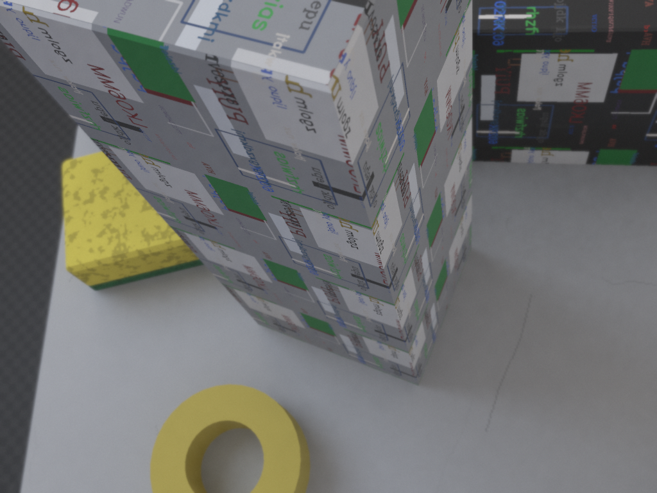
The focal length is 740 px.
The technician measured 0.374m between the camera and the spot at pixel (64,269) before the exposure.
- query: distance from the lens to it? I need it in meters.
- That's 0.374m.
